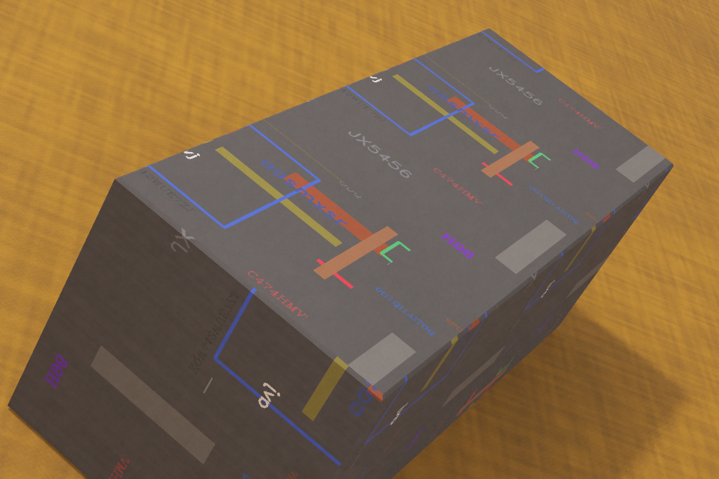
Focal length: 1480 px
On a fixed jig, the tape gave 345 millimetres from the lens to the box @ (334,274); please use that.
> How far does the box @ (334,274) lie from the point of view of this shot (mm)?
345 millimetres
